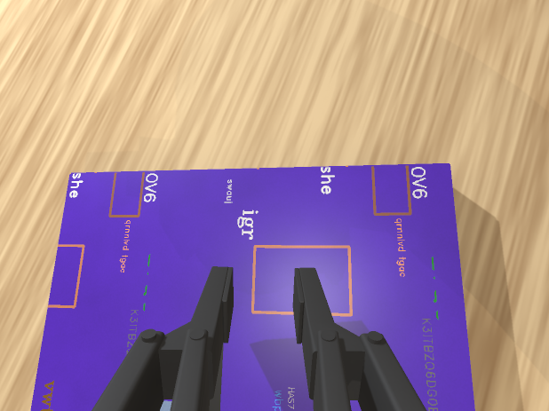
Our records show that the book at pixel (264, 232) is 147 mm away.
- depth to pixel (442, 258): 135 mm.
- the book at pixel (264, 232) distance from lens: 147 mm.
